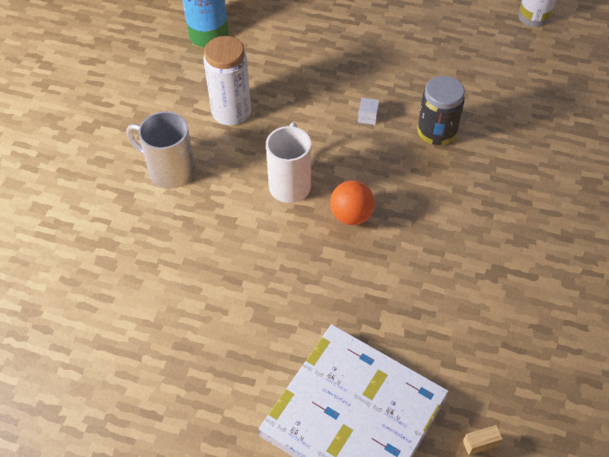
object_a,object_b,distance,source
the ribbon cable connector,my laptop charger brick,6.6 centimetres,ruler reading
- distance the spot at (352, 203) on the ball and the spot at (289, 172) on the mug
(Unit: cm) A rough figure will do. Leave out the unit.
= 11
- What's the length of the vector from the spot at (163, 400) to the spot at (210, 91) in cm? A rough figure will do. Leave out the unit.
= 52
